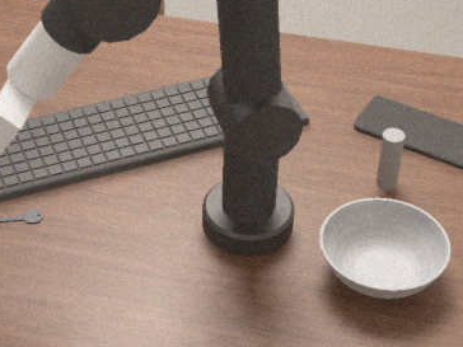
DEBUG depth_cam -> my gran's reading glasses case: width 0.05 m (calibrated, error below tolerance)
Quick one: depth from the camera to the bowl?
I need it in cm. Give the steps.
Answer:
Real size: about 14.1 cm
Edge pixels: (322, 248), (449, 248)
Apparent size = 449 - 322 = 127 px
Focal length: about 1240 px
Depth = focal length * real size / apparent size = 1240 * 14.1 / 127 = 137.7 cm
